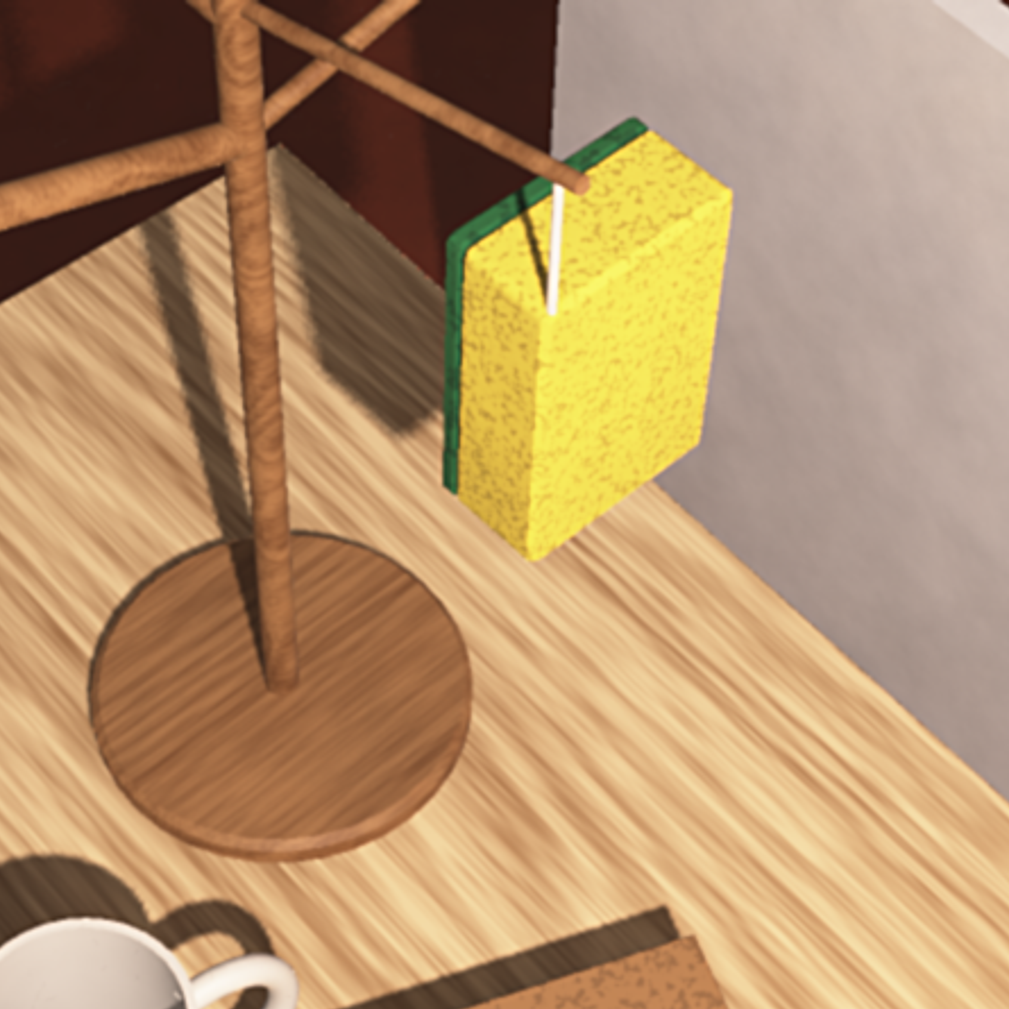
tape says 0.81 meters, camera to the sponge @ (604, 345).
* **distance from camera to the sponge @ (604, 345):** 0.81 meters
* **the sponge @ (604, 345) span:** 0.134 meters
